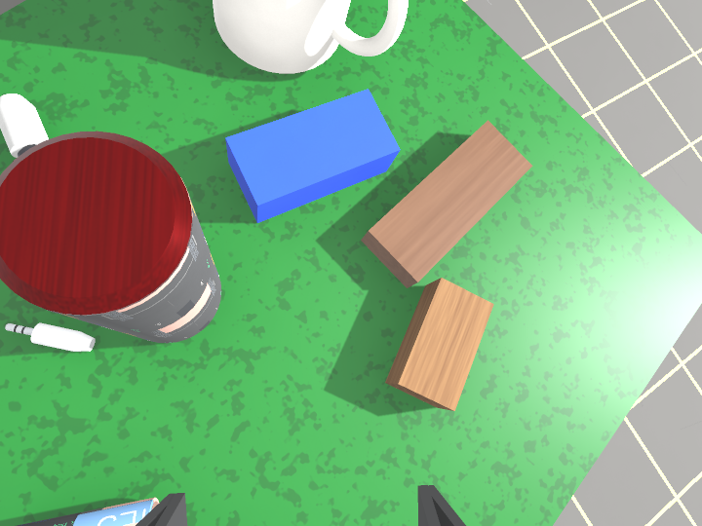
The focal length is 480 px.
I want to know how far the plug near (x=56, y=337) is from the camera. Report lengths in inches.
Its depth is about 9.1 inches.
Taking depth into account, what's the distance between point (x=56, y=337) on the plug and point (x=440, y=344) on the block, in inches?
Straight line: 7.5 inches.
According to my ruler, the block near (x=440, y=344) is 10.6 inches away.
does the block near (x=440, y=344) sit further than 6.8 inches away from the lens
Yes.
